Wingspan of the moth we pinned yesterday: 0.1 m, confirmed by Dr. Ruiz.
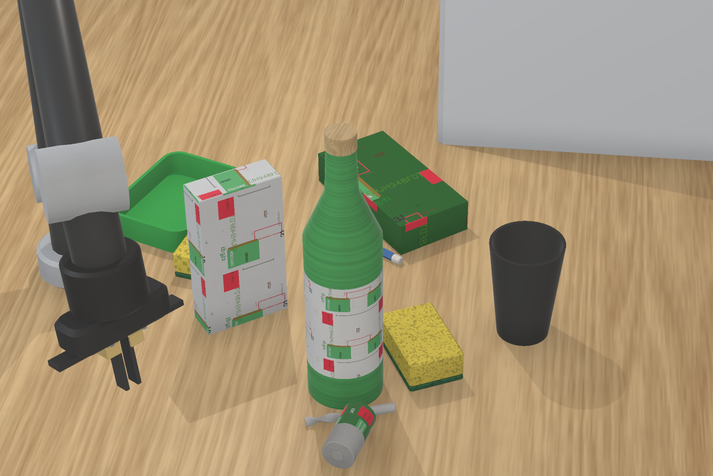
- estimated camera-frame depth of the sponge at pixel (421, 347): 1.7 m
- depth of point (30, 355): 1.75 m
